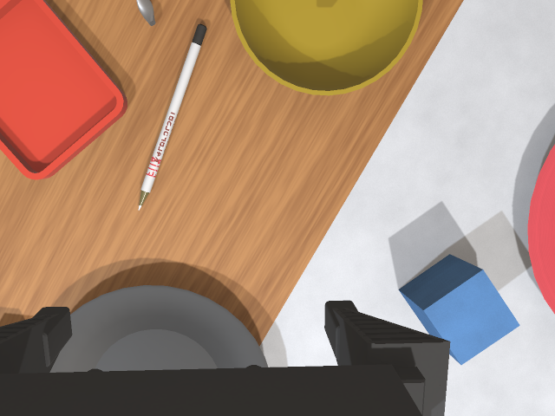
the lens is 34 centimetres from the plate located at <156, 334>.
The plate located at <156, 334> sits 34 centimetres from the camera.
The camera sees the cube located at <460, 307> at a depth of 31.4 centimetres.
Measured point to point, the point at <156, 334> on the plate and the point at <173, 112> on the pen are 16.5 centimetres apart.
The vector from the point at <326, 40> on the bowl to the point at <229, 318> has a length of 21.1 centimetres.
